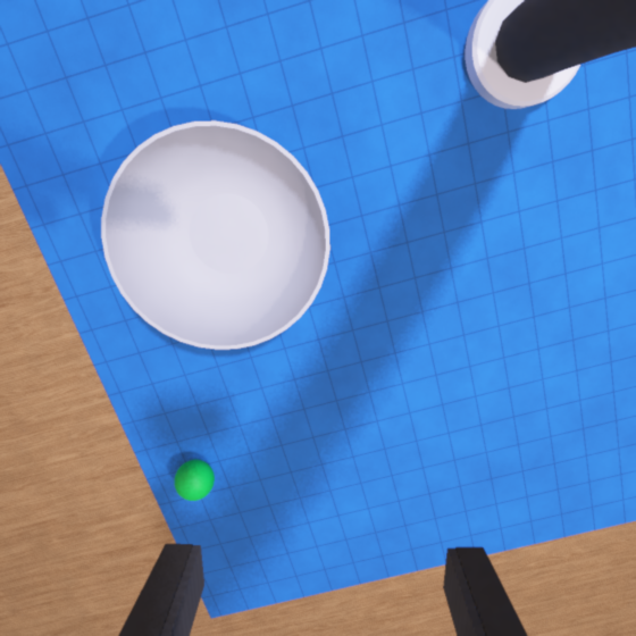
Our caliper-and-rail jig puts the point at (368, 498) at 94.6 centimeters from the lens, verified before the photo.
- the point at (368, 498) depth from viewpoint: 94.6 centimeters.
